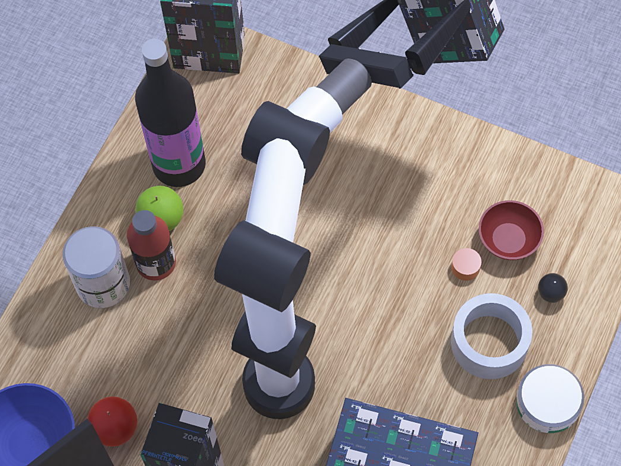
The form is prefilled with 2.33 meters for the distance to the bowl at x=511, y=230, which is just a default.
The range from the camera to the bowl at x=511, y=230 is 1.97 meters.
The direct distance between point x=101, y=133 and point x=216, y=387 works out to 1.3 meters.
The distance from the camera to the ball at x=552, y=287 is 1.89 meters.
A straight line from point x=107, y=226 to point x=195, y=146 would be 0.17 meters long.
